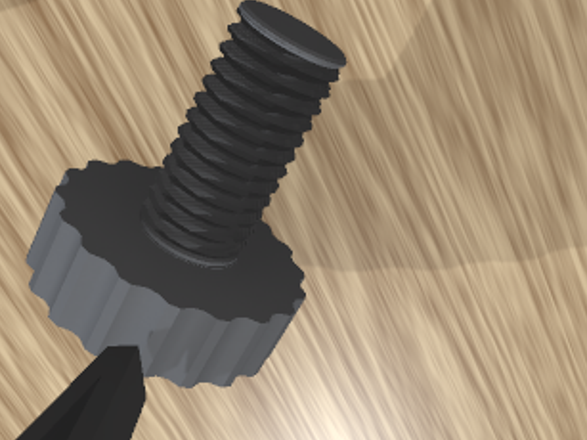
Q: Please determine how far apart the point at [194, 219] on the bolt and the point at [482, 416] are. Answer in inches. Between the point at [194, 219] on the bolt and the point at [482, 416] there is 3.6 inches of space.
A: 3.6
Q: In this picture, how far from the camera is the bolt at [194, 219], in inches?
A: 5.3
